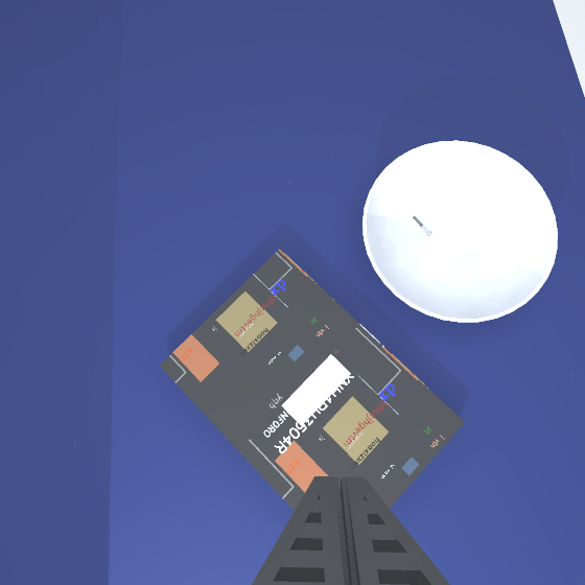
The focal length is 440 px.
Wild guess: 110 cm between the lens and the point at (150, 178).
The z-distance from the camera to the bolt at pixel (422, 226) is 42 cm.
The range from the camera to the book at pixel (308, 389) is 38 cm.
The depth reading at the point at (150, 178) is 45 cm.
